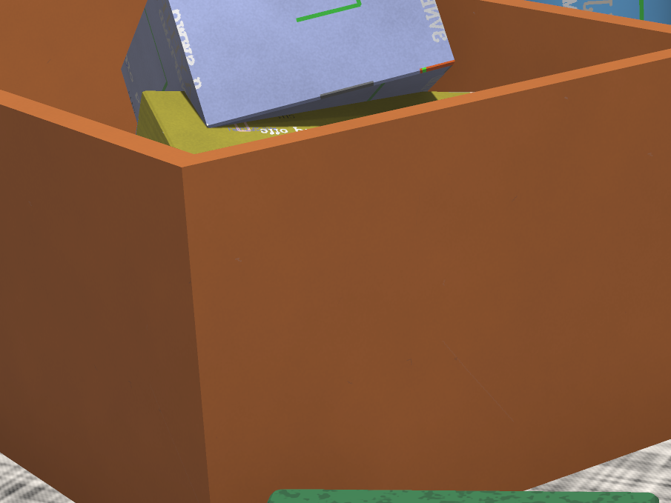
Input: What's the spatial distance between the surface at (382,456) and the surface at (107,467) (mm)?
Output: around 82 mm
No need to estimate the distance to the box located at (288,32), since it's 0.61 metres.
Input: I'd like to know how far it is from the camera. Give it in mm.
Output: 610 mm
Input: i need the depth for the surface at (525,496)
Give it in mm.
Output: around 500 mm
